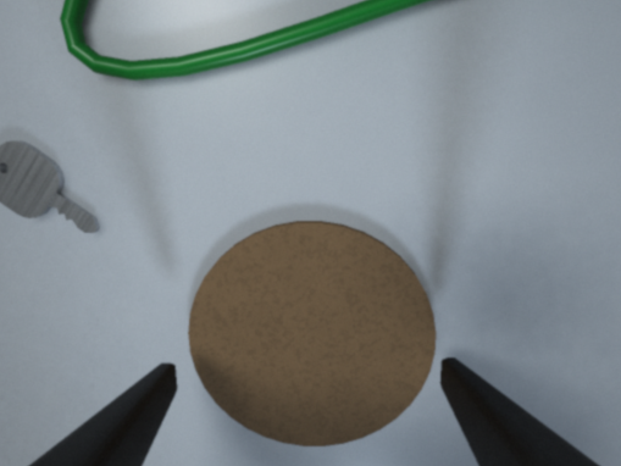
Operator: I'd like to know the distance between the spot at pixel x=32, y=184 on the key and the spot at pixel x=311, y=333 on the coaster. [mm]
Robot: A straight line from the spot at pixel x=32, y=184 on the key to the spot at pixel x=311, y=333 on the coaster would be 122 millimeters long.
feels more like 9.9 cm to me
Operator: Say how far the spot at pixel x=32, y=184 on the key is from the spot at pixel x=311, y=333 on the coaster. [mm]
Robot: Measured in 3D, the distance from the spot at pixel x=32, y=184 on the key to the spot at pixel x=311, y=333 on the coaster is 122 millimeters.
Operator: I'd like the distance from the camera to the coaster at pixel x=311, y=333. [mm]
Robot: Relative to the camera, the coaster at pixel x=311, y=333 sits at a depth of 160 millimeters.
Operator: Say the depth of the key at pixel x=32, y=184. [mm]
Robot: The scene depth at the key at pixel x=32, y=184 is 150 millimeters.
